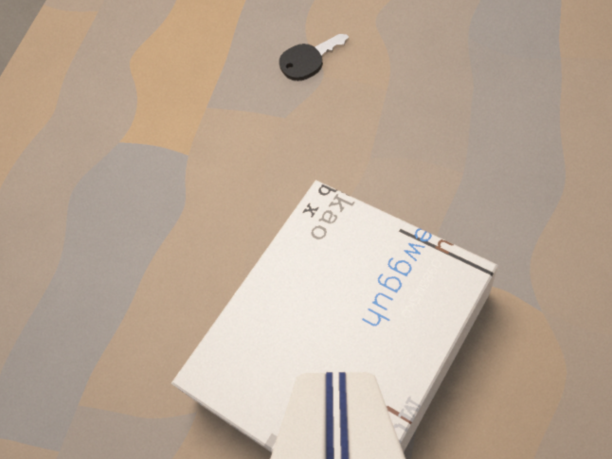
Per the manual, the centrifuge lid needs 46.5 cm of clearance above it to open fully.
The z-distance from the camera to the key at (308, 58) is 32.7 cm.
